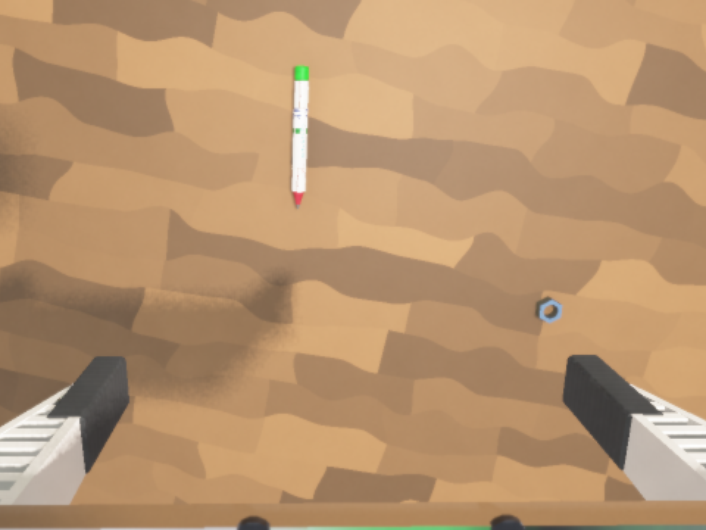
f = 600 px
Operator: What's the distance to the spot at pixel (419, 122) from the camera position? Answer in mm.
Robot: 417 mm.
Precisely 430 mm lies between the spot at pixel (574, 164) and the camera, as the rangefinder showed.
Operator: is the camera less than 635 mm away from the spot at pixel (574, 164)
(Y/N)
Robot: Y.
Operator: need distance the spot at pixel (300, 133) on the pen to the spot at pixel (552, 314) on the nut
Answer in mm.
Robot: 227 mm.
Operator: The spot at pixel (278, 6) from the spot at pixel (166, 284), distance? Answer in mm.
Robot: 205 mm.
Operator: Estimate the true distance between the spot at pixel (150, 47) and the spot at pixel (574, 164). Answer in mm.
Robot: 297 mm.
